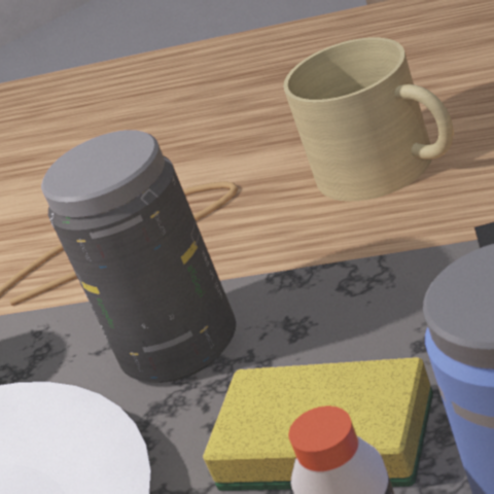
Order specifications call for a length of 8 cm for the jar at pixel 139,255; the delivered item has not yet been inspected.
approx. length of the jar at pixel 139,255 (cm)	16
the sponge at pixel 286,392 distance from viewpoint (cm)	72
